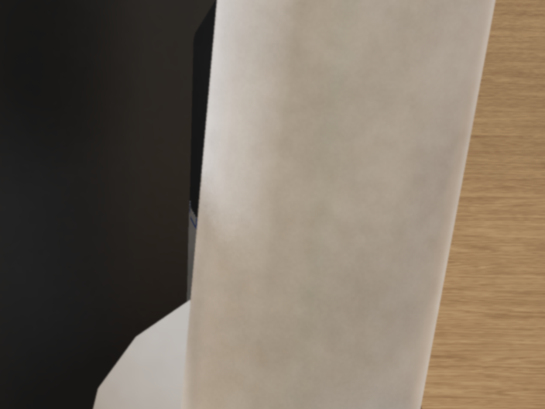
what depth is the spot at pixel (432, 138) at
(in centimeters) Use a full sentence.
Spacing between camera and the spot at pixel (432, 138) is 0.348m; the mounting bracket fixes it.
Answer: The spot at pixel (432, 138) sits 34.8cm from the camera.
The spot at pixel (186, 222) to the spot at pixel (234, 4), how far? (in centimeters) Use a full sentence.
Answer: The Euclidean distance from the spot at pixel (186, 222) to the spot at pixel (234, 4) measures 34.5cm.
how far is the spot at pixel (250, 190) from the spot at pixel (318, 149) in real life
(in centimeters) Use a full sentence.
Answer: The straight-line distance between the spot at pixel (318, 149) and the spot at pixel (250, 190) is 2.3cm.
